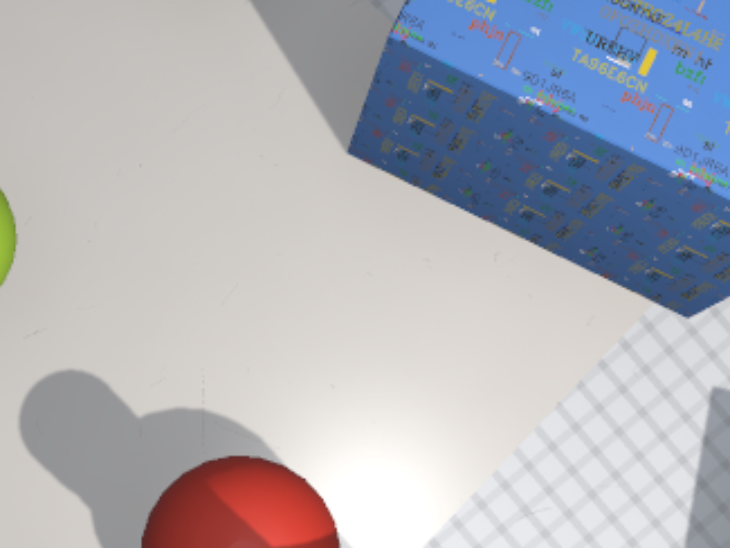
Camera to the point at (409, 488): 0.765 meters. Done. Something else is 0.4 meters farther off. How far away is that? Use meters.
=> 1.165 meters.
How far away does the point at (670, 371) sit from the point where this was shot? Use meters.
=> 0.779 meters.
